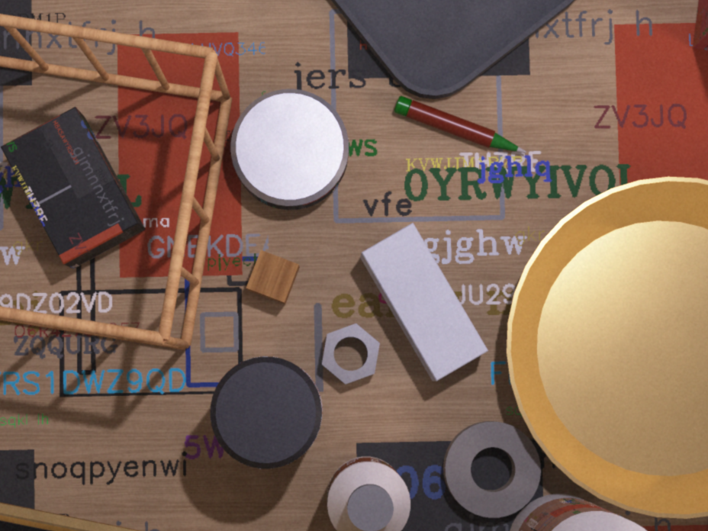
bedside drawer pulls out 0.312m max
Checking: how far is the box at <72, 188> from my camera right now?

The box at <72, 188> sits 1.069m from the camera.

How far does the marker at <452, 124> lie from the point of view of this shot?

The marker at <452, 124> sits 1.109m from the camera.

